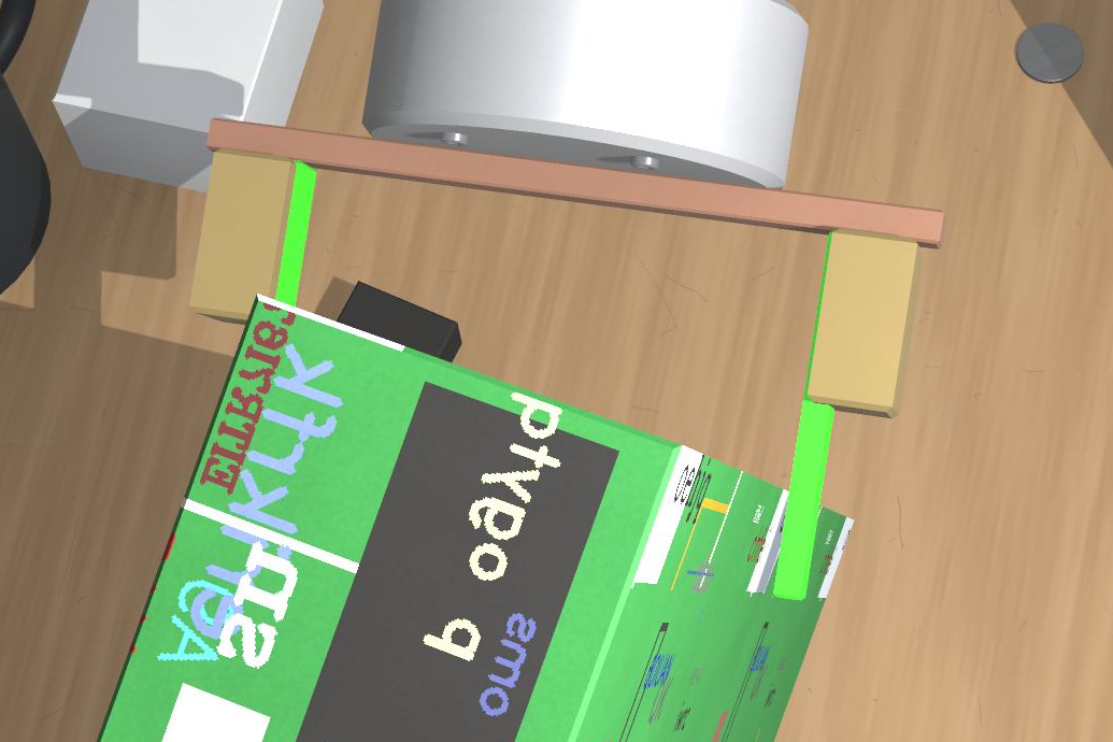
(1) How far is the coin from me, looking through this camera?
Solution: Its depth is about 85.8 centimeters.
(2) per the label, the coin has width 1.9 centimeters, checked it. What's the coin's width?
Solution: 1.9 centimeters
